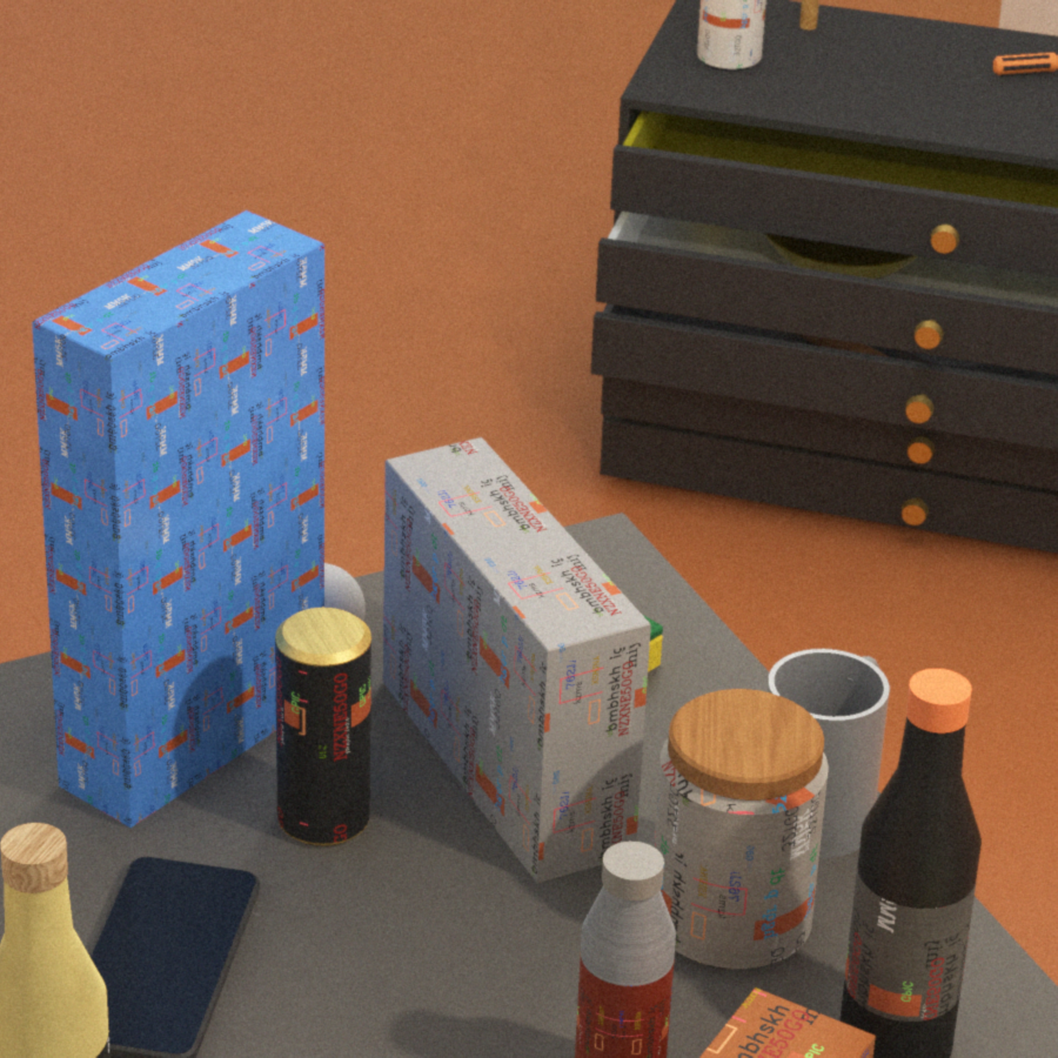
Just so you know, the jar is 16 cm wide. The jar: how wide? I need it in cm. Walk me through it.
Actual size ≈ 16.0 cm (your figure)
Answer: 16.0 cm
